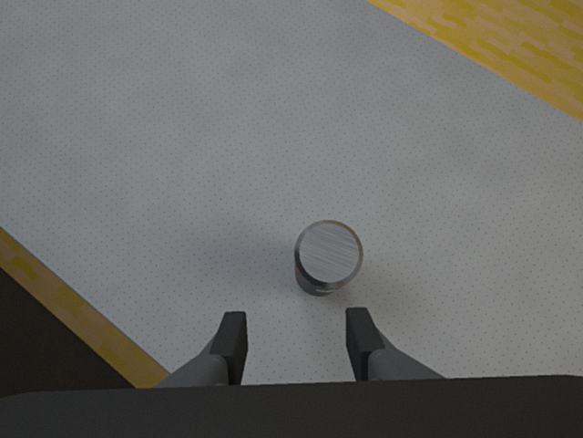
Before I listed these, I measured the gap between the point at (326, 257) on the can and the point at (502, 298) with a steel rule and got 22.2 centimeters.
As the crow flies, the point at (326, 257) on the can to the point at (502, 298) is 22.2 centimeters.
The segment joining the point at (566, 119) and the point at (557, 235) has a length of 13.8 centimeters.
